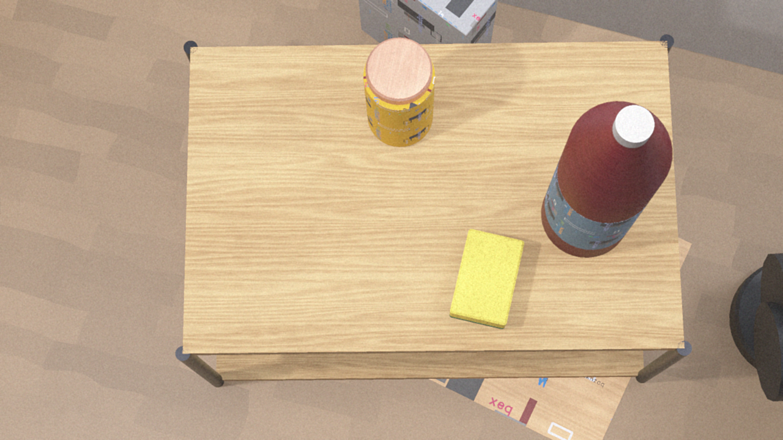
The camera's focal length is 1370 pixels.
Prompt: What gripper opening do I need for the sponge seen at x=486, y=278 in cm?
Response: around 5.5 centimetres

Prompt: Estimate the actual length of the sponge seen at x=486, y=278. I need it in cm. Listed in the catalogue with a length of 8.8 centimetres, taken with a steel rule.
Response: 8.8 centimetres

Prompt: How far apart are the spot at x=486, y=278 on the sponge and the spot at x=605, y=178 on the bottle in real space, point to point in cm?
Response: around 24.1 centimetres

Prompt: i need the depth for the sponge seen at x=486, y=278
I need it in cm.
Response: around 131.4 centimetres

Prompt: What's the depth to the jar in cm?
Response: around 123.3 centimetres

